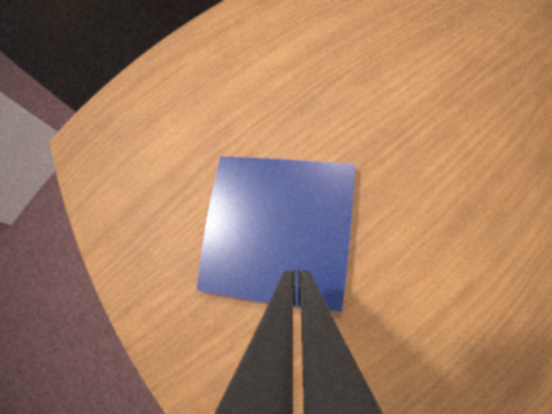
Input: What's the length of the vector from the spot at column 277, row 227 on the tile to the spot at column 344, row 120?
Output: 8.6 cm
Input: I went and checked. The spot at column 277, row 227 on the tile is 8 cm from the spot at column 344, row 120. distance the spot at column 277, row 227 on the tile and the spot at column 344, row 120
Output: 8 cm
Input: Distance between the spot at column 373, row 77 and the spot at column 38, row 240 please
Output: 145.5 cm
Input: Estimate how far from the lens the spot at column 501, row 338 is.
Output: 12.9 cm
